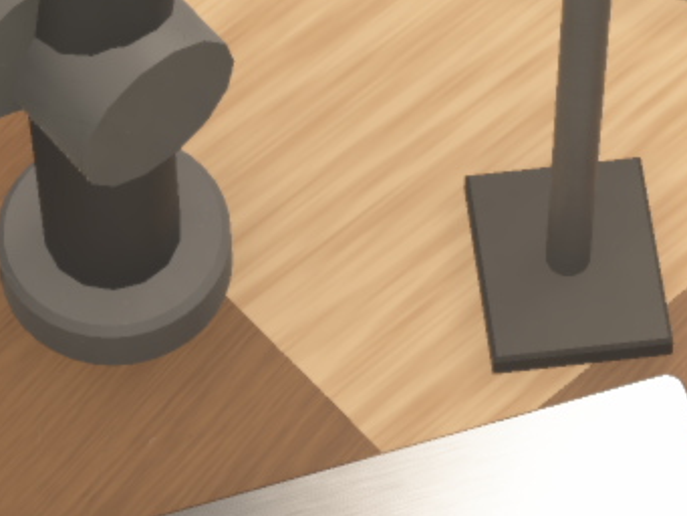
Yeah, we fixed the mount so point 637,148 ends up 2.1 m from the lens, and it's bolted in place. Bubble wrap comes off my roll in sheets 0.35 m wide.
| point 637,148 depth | 2.1 m |
